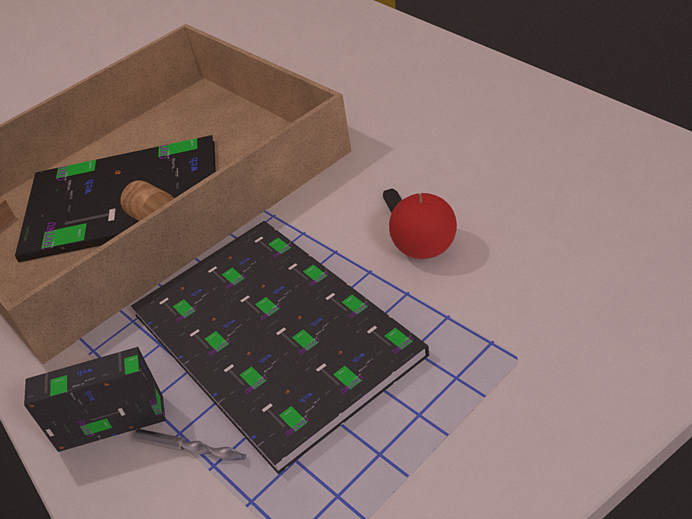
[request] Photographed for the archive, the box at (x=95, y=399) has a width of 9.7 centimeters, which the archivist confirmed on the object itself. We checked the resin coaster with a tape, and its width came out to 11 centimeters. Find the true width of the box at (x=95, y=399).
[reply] 9.7 centimeters
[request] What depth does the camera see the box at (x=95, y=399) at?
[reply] About 60 centimeters
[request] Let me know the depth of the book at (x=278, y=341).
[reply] About 65.7 centimeters
